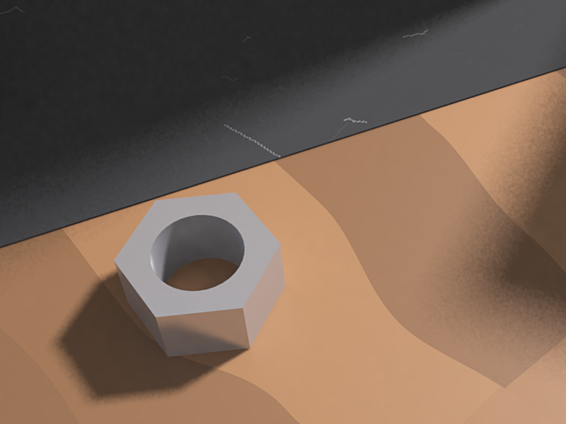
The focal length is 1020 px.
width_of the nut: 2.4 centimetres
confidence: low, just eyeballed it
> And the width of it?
3.6 centimetres
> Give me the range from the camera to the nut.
23.9 centimetres
